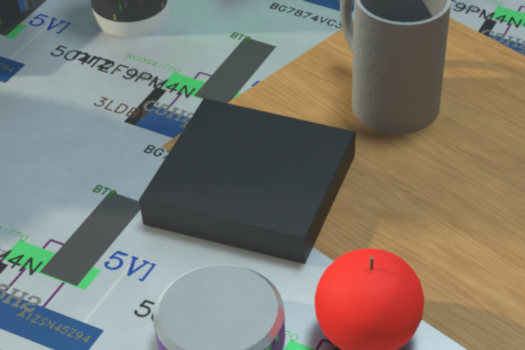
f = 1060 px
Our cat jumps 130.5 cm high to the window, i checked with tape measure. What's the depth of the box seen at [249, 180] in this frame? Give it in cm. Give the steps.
Real span: about 13.0 cm
Endpoints: (166, 157), (335, 199)
Apparent span = sqrt((335 - 166)^2 + (199 - 157)^2) = 174 px
Distance = focal length * real span / apparent span = 1060 * 13.0 / 174 = 79.2 cm
